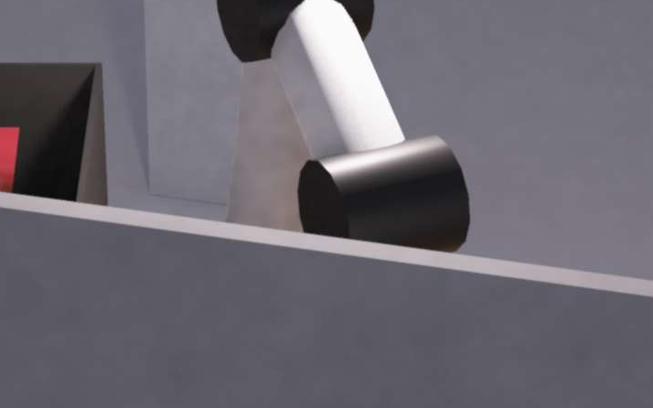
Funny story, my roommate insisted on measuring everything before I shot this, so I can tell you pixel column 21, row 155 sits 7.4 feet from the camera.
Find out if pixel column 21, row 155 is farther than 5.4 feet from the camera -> Yes.
